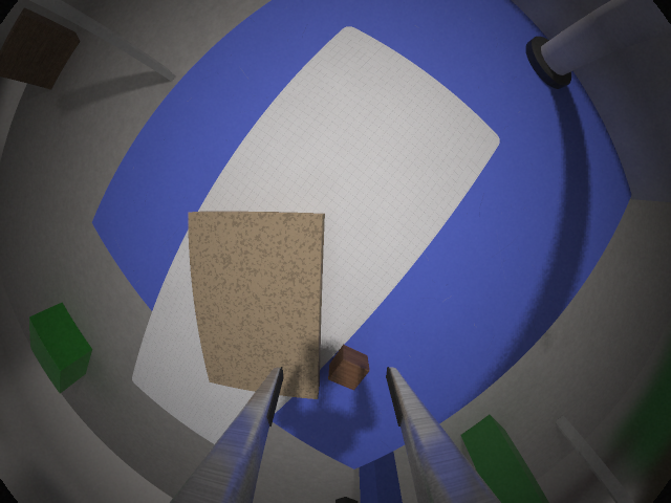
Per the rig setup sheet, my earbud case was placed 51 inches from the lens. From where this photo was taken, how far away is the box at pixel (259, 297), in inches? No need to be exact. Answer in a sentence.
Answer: The camera sees the box at pixel (259, 297) at a depth of 10 inches.
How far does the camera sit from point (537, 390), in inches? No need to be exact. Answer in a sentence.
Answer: Seen from the camera, point (537, 390) lies at a depth of 51 inches.
